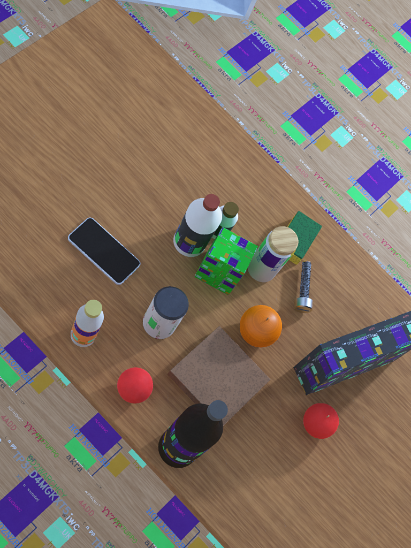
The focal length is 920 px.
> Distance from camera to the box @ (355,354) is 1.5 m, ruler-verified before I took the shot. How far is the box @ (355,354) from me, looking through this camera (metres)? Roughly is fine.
1.5 m
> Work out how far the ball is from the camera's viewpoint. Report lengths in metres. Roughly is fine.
1.5 m
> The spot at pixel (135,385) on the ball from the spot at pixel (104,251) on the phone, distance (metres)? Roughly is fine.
0.3 m
